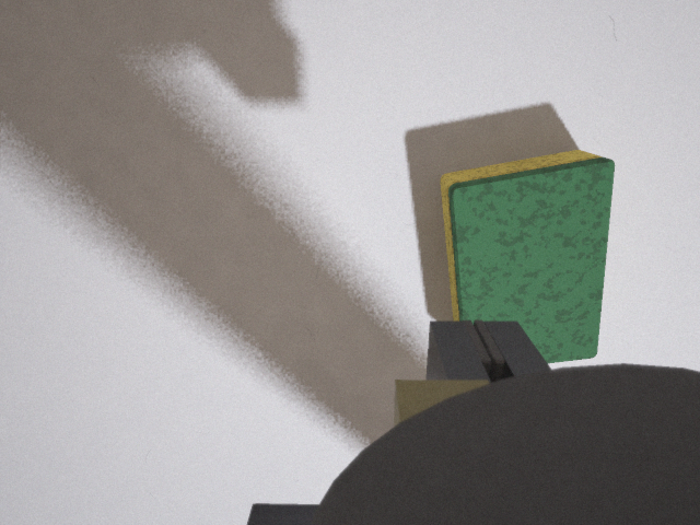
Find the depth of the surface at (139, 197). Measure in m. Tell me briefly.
Approximately 0.187 meters.
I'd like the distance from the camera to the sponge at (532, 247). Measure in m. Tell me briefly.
0.162 meters from the camera.
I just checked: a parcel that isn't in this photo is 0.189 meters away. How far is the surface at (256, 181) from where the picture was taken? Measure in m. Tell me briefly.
Approximately 0.182 meters.
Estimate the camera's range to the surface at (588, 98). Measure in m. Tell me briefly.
The surface at (588, 98) sits about 0.161 meters away.
